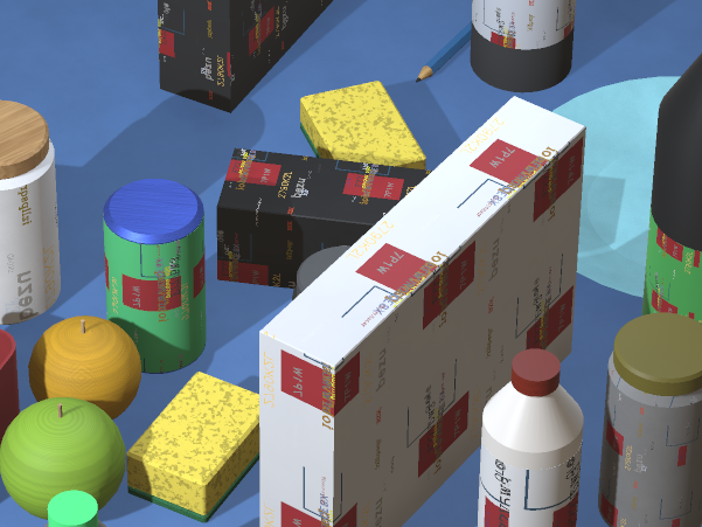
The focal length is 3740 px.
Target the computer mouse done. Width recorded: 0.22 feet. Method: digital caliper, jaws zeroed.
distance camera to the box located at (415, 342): 7.6 feet.
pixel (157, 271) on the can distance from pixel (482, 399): 0.8 feet.
